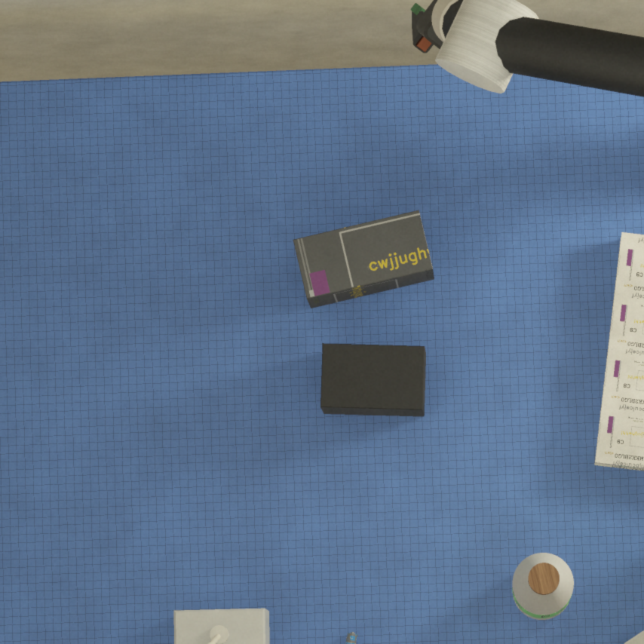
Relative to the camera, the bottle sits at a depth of 3.46 meters.
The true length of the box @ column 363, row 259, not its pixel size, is 0.13 meters.
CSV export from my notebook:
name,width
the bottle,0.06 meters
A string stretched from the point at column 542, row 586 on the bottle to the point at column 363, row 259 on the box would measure 0.41 meters.
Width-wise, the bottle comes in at 0.06 meters.
